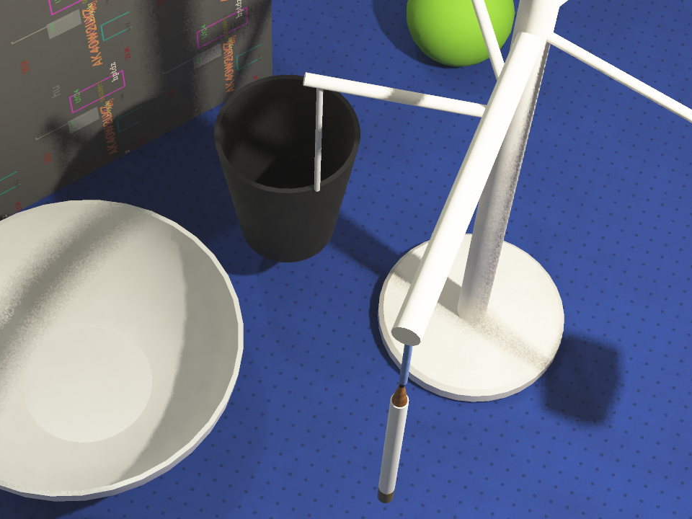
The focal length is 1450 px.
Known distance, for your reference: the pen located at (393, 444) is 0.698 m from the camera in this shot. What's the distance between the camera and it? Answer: 0.698 m
